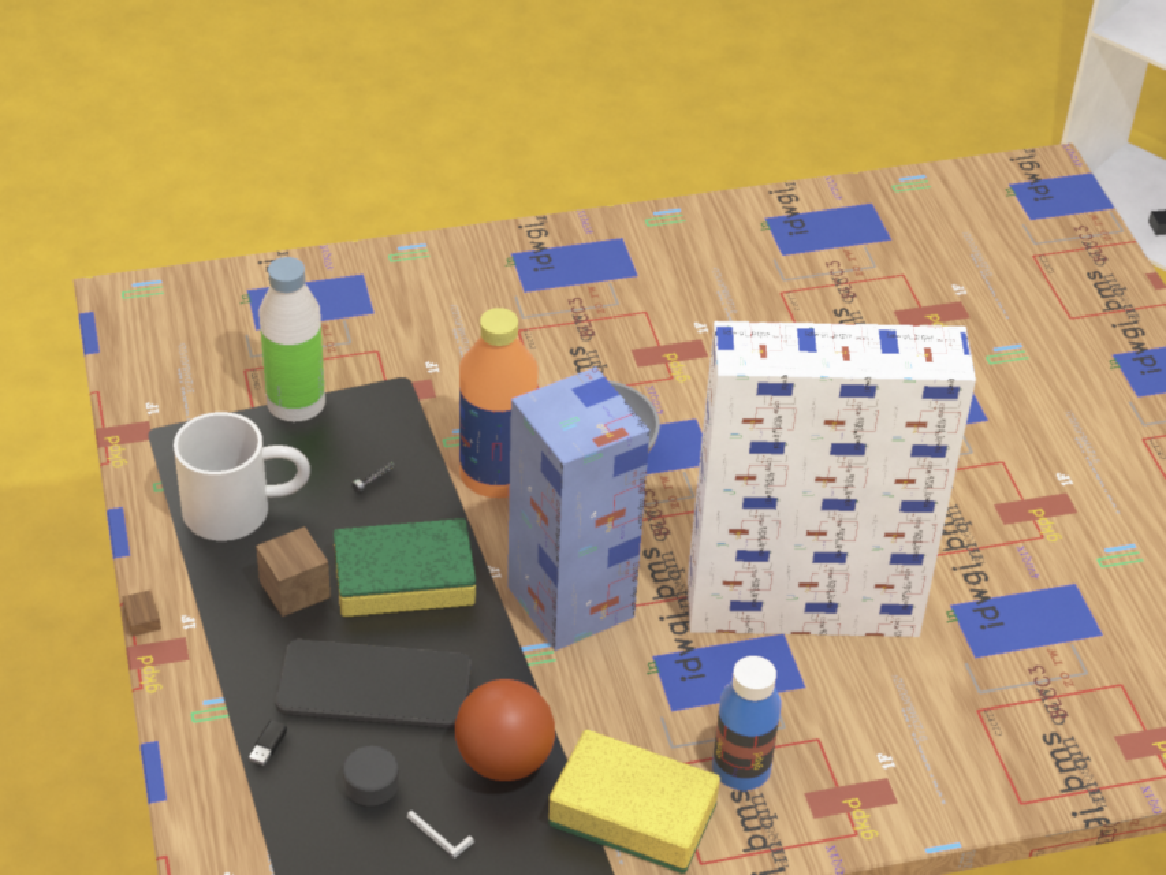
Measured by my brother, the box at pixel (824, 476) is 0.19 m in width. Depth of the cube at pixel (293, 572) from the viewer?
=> 1.81 m
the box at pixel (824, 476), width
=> 0.19 m
